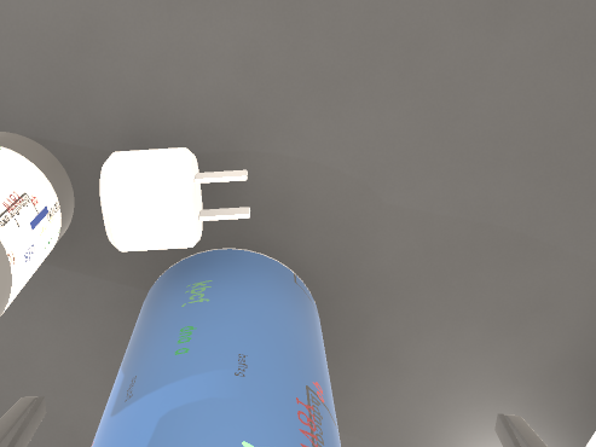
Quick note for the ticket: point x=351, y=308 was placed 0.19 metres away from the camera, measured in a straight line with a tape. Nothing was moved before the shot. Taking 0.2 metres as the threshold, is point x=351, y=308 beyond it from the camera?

no

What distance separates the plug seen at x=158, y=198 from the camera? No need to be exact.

0.15 metres

